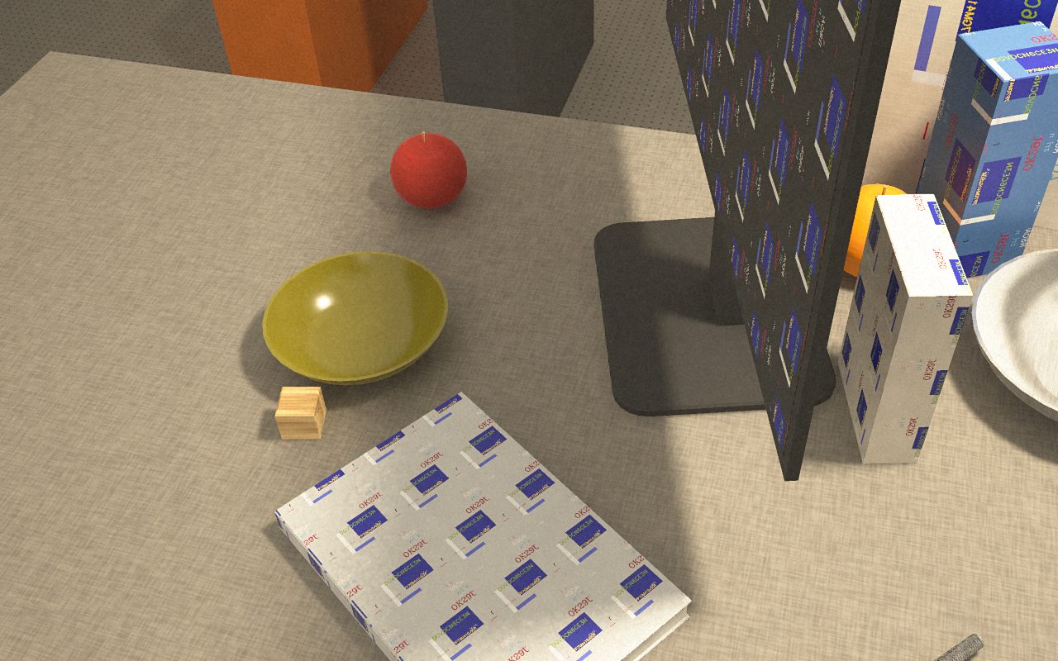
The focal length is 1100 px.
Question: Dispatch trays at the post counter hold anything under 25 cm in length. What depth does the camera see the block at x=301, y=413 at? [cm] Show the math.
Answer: Real size: about 3.6 cm
Edges: (275, 413), (325, 413)
Size in pixels = 325 - 275 = 50 px
Depth = focal length * real size / size in pixels = 1100 * 3.6 / 50 = 79.2 cm
